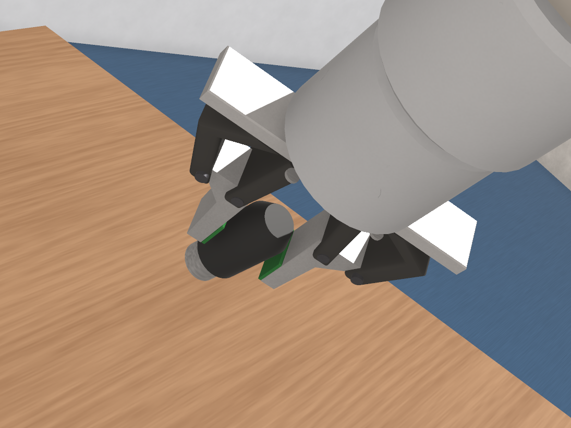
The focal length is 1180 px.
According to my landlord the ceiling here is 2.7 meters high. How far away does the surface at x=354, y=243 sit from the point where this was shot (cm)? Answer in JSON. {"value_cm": 41.7}
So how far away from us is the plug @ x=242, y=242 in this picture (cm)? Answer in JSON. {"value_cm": 42.1}
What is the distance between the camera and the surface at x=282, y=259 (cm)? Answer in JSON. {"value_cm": 42.8}
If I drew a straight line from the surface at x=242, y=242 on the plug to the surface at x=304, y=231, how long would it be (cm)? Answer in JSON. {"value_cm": 2.3}
